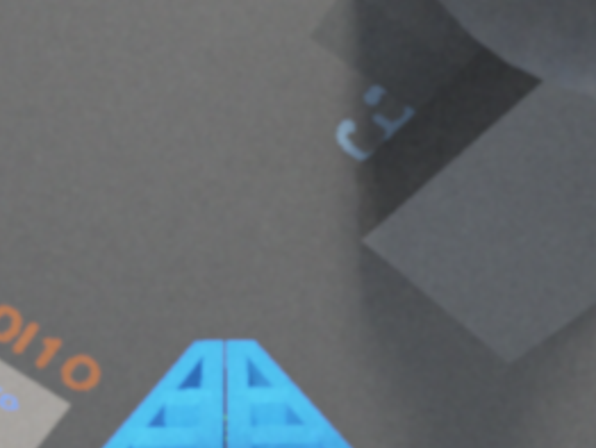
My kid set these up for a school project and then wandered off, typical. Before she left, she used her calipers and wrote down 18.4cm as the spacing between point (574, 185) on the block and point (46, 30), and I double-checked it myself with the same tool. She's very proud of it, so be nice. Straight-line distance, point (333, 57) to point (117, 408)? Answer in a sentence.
In the real scene, point (333, 57) and point (117, 408) are separated by 19.5cm, point to point.
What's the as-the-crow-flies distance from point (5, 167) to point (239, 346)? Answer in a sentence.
The vector from point (5, 167) to point (239, 346) has a length of 15cm.
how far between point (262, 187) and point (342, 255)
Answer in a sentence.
Between point (262, 187) and point (342, 255), the distance is 4.3cm.
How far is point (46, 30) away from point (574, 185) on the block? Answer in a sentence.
Taking depth into account, point (574, 185) on the block and point (46, 30) are 18.4cm apart.
